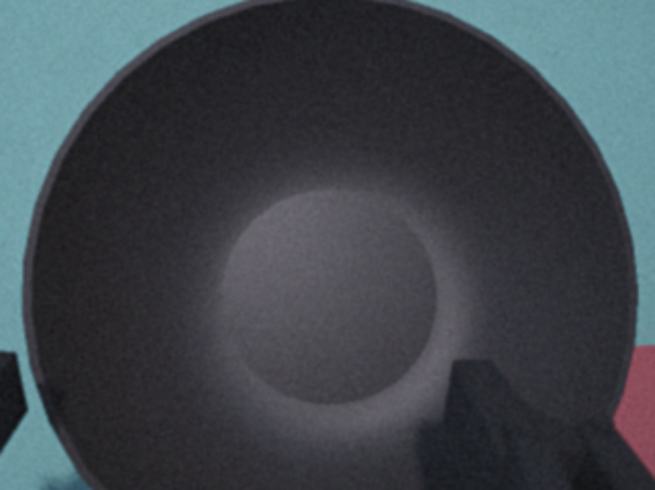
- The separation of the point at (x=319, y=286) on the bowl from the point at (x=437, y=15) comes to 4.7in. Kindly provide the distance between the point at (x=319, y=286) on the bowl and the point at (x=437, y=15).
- 4.7in
